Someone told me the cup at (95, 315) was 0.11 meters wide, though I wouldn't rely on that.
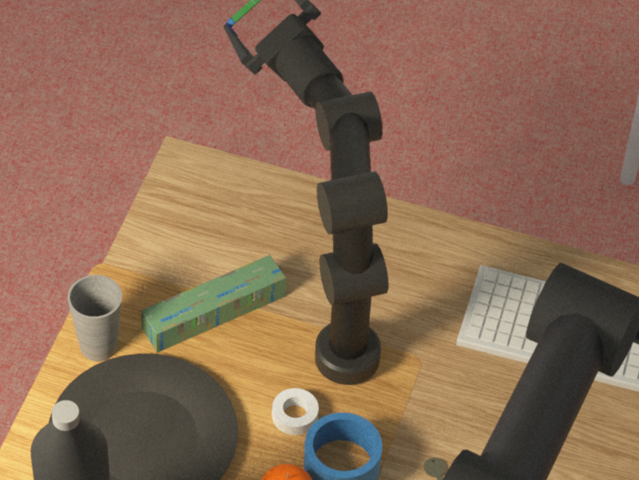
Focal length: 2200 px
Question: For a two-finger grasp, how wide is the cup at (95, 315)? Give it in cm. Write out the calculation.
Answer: Distance from the camera ≈ 278.7 cm
Edge pixels: (74, 323), (120, 312)
Size in pixels = √((120 − 74)² + (323 − 312)²) = 47 px
Real size = distance from the camera × size in pixels / focal length = 278.7 × 47 / 2200 = 6.0 cm
